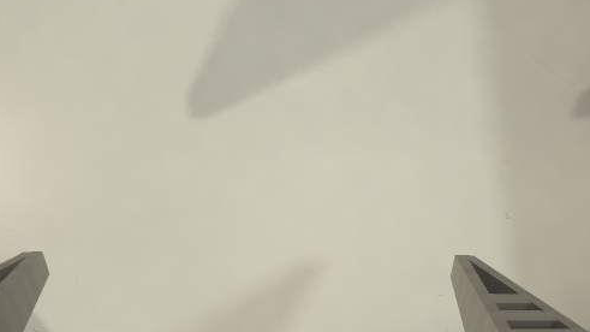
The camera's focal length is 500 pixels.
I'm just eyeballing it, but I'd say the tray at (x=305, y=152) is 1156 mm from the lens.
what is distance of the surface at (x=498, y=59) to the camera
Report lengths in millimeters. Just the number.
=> 116
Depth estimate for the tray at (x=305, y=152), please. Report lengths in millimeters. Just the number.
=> 129
